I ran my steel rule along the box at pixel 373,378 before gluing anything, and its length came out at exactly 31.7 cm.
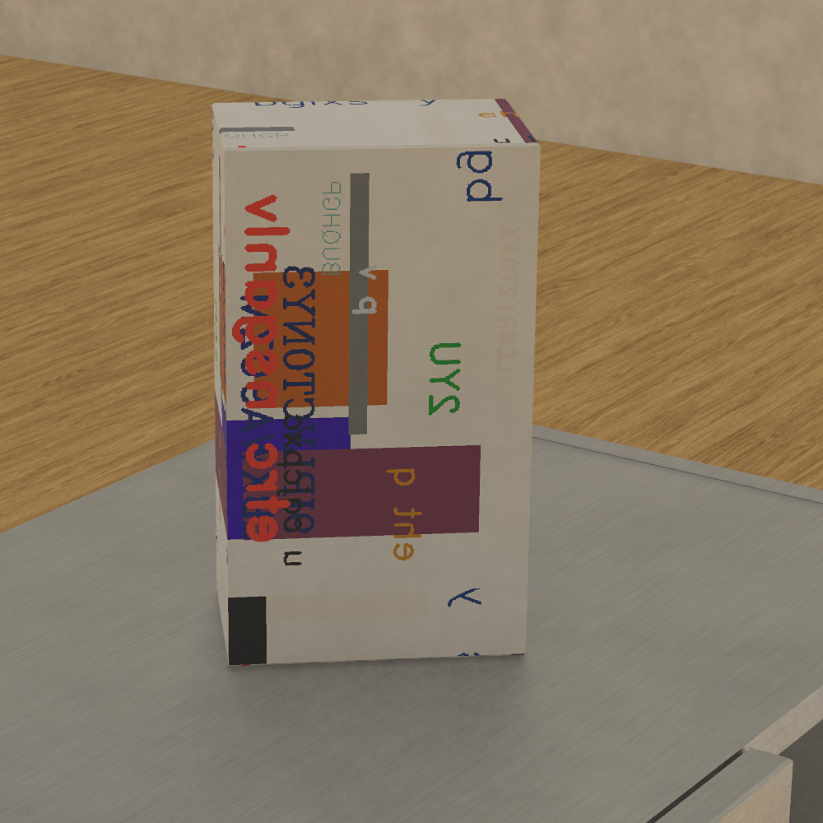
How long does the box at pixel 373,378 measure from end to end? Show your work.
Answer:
Real size = 31.7 cm (from the question)
No estimate is needed, so the answer is 31.7 cm.
